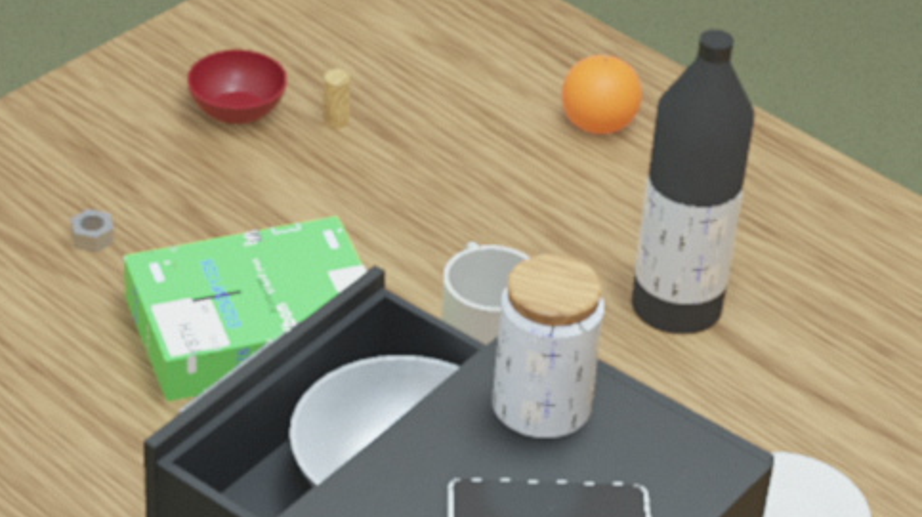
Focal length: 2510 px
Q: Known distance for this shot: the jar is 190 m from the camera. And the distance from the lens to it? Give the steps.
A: 190 m can't be right, so I'll go by the picture.
Real span ≈ 14.1 cm
Edges: (536, 436), (558, 256)
Span in pixels = √((558 - 536)² + (436 - 256)²) = 181 px
Distance = focal length · real span / span in pixels = 2510 · 14.1 / 181 = 195.5 cm
